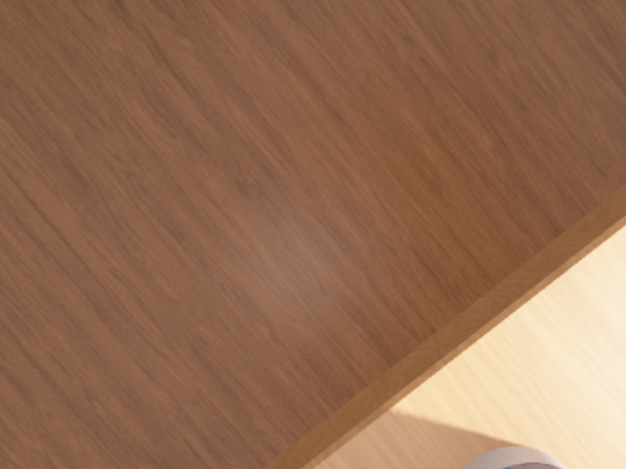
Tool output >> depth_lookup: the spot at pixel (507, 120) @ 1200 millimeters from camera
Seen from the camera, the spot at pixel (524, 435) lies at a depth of 279 millimeters.
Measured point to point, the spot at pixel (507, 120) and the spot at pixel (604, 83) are 149 millimeters apart.
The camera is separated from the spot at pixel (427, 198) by 1199 millimeters.
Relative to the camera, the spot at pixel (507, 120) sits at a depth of 1200 millimeters.
